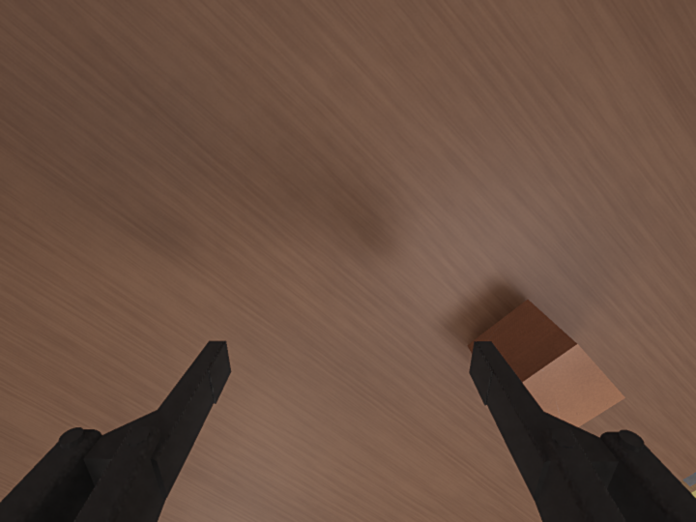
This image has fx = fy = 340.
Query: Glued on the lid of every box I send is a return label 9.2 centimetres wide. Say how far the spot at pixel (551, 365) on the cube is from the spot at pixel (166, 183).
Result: ~18.2 centimetres
